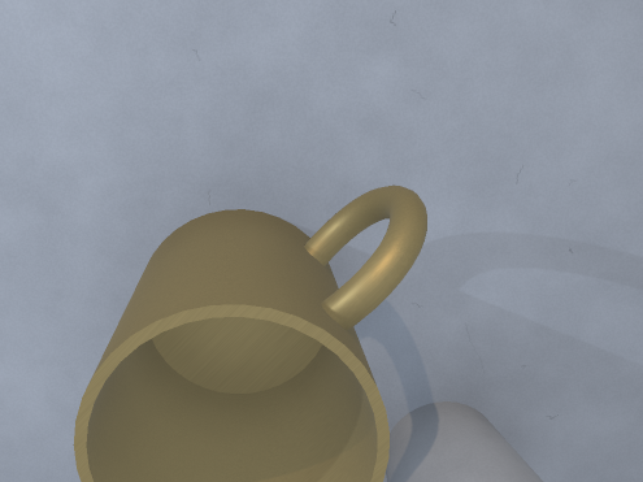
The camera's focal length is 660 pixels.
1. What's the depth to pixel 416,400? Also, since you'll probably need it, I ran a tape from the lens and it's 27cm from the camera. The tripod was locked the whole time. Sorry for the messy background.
27cm
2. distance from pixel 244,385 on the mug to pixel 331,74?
12.2cm
